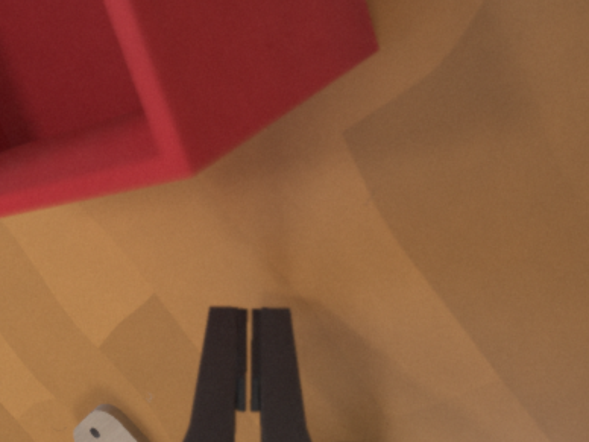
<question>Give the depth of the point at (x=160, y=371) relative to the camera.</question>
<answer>17.9 cm</answer>
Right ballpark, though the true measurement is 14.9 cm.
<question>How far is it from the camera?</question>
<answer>14.9 cm</answer>
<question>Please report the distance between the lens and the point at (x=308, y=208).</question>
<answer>11.5 cm</answer>
